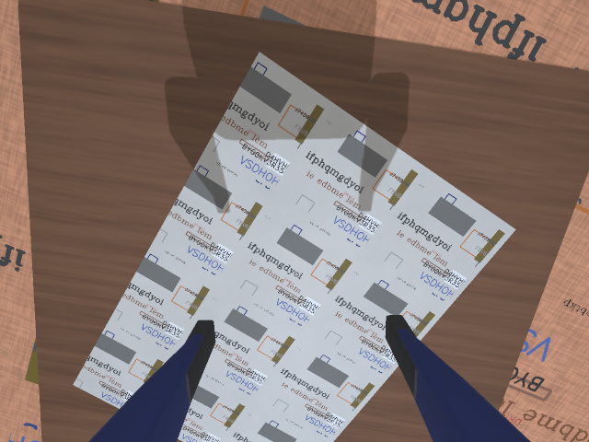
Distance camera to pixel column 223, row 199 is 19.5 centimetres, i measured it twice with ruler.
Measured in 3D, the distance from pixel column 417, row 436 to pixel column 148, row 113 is 28 centimetres.
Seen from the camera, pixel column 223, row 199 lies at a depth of 19.5 centimetres.
